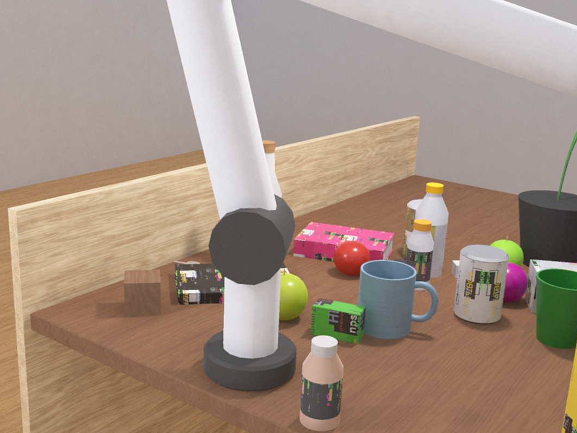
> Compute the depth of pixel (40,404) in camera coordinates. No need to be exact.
~1.21 m
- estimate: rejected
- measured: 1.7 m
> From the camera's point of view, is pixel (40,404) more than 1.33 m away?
Yes
